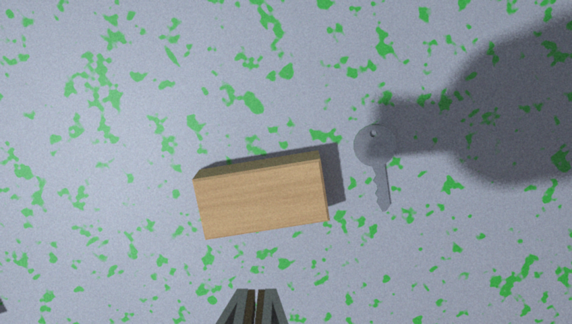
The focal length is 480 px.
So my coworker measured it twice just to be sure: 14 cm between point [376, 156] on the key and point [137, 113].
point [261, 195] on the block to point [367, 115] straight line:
8 cm
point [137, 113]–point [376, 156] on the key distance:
14 cm
